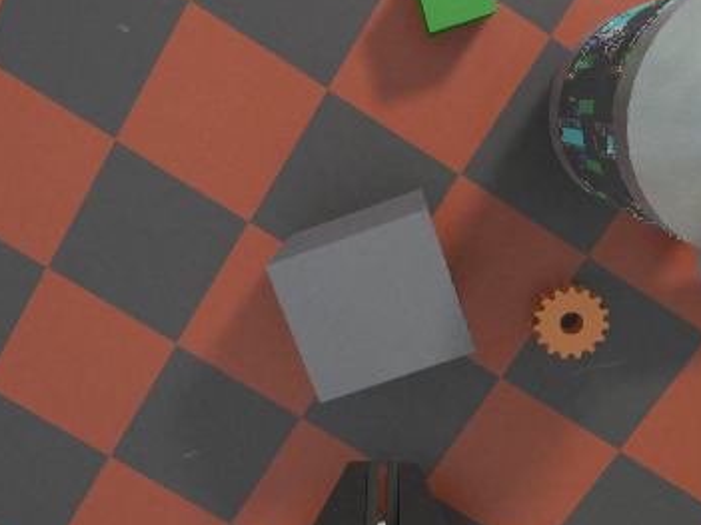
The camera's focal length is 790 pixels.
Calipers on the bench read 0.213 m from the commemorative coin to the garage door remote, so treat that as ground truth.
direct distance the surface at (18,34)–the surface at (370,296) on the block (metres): 0.141
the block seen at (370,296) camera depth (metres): 0.212
